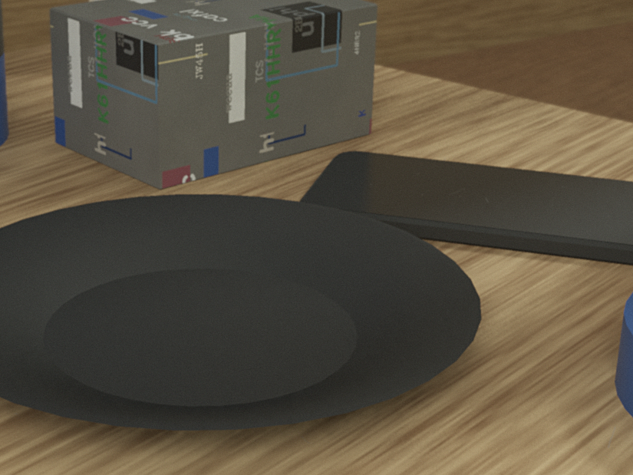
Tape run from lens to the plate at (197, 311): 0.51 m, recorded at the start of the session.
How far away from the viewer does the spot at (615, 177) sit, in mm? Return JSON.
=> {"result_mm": 678}
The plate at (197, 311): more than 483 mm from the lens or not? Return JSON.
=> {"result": true}
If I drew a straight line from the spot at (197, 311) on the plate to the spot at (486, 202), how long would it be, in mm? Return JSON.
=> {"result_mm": 163}
